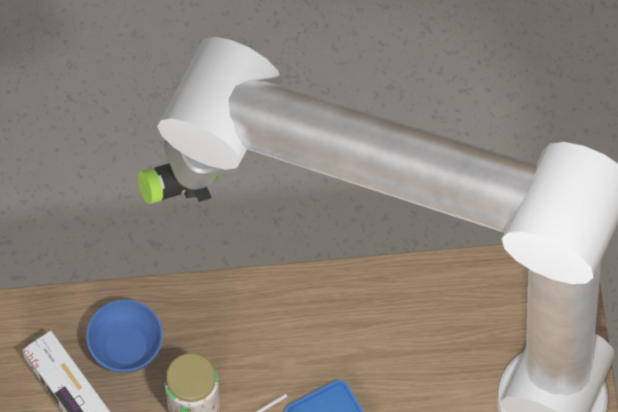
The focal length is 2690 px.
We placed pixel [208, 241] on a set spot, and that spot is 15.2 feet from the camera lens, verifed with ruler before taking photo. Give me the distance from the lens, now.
15.2 feet
